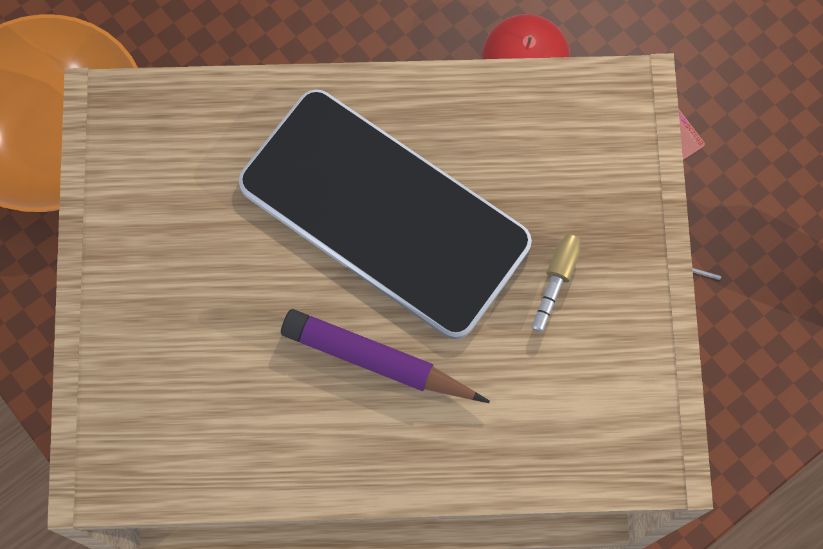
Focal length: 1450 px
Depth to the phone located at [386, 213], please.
The camera is 73.8 centimeters from the phone located at [386, 213].
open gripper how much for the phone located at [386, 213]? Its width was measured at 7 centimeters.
You said it's 7 centimeters.
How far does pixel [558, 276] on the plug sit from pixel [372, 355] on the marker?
It comes to 10.2 centimeters.
